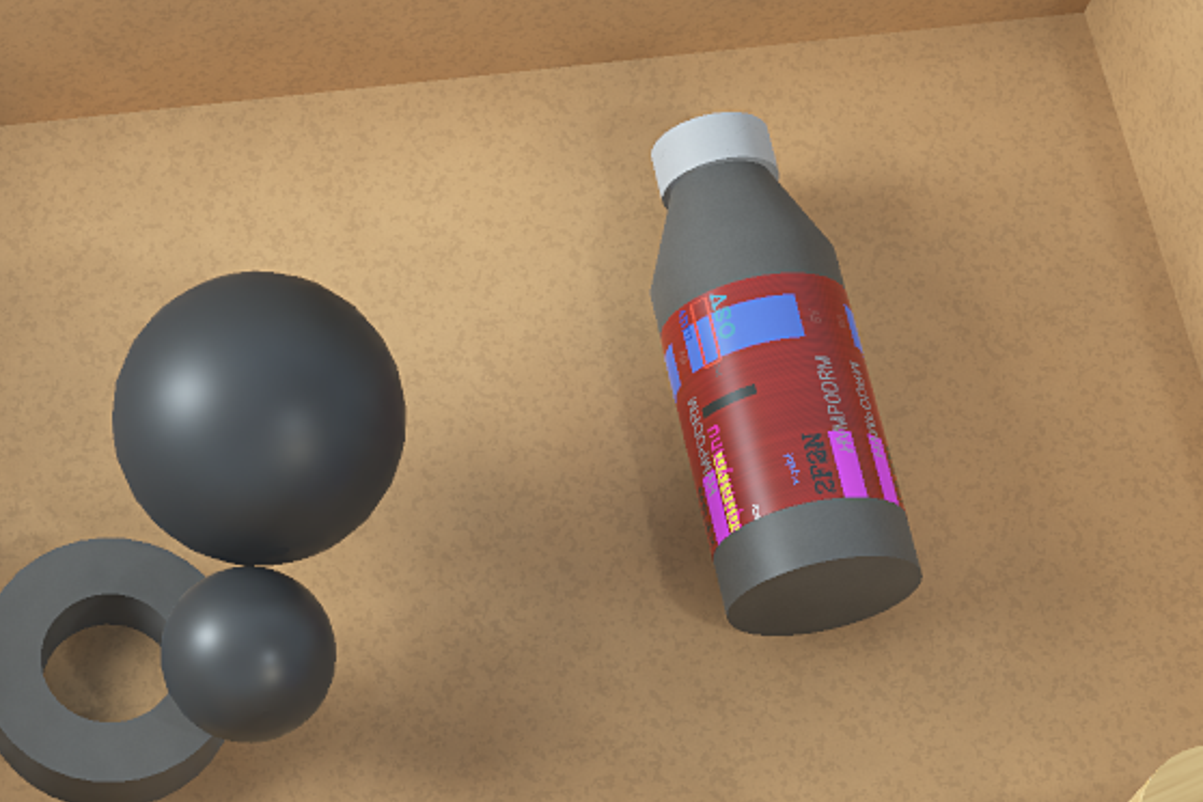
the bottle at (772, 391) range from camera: 74.3 centimetres
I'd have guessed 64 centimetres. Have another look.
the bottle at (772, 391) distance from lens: 74.3 centimetres
